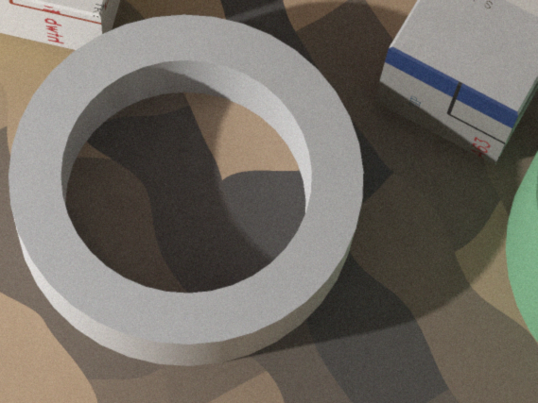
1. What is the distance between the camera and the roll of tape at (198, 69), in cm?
53.9 centimeters
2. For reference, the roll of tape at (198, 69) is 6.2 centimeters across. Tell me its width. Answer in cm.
6.2 centimeters
